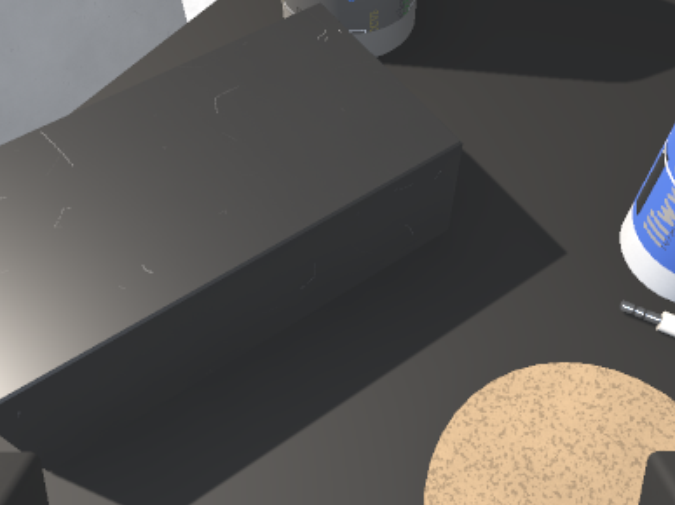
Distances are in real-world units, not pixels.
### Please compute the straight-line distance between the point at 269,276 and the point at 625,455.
~12.1 cm.

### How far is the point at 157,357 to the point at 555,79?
~20.5 cm.

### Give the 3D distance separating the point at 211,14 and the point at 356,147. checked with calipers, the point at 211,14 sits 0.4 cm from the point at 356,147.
I think there's been a mix-up: it looks like 15 cm, not 0.4 cm.

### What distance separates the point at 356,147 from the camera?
~22.5 cm.

